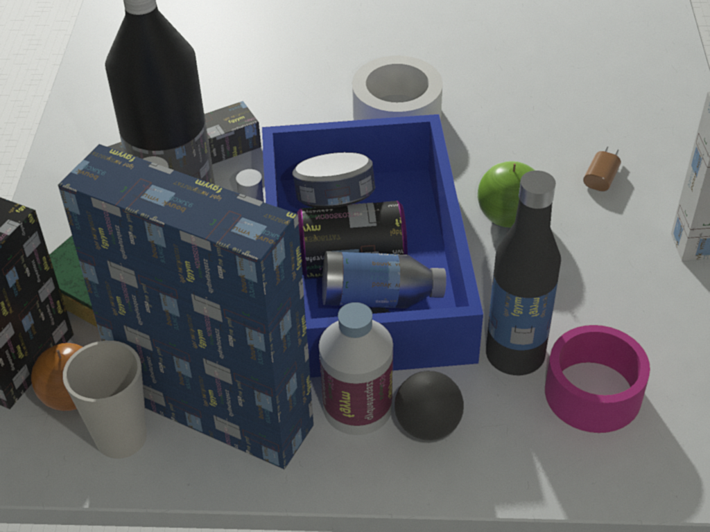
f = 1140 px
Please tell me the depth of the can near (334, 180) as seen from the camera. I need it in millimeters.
1172 mm

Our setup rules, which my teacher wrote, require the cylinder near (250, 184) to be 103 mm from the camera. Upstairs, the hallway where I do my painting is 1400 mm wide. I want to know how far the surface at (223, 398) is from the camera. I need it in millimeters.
1021 mm

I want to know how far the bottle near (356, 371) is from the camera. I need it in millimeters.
1014 mm

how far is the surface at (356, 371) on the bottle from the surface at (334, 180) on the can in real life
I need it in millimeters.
242 mm

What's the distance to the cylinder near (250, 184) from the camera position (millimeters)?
1265 mm

